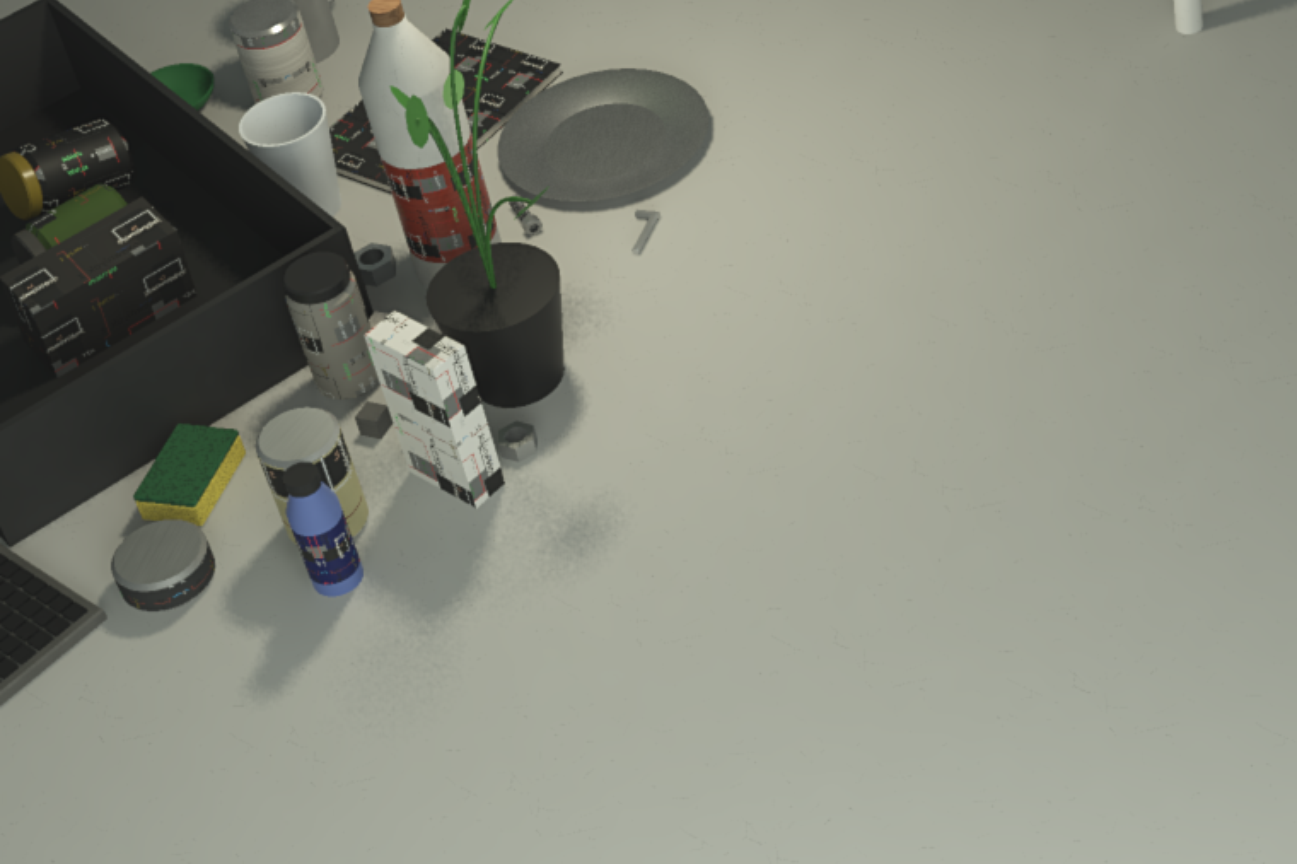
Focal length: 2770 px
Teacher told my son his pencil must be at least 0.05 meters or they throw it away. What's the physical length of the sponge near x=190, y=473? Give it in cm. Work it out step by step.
Depth ≈ 249.3 cm
Edge pixels: (162, 520), (217, 427)
Size in the image = sqrt((217 - 162)^2 + (520 - 427)^2) = 108 px
True size = depth * size in the image / focal length = 249.3 * 108 / 2770 = 9.7 cm
